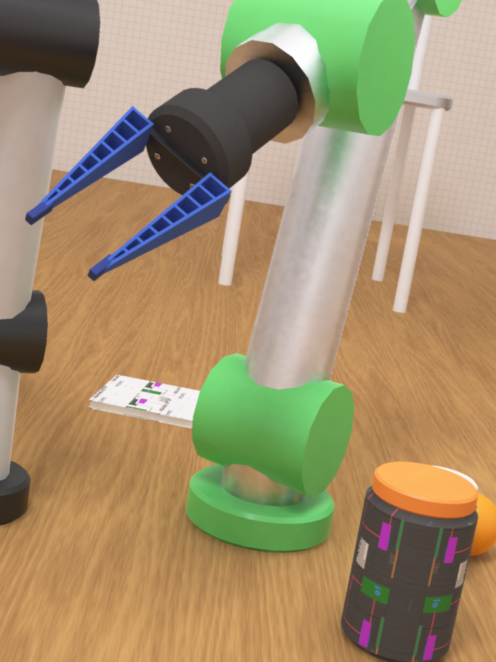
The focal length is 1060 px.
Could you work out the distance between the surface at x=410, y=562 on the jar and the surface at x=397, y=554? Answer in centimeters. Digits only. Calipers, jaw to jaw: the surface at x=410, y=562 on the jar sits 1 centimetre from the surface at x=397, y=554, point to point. 1
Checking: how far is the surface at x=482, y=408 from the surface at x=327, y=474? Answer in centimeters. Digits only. 58
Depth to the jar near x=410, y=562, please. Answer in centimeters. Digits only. 71
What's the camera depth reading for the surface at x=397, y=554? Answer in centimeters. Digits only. 71
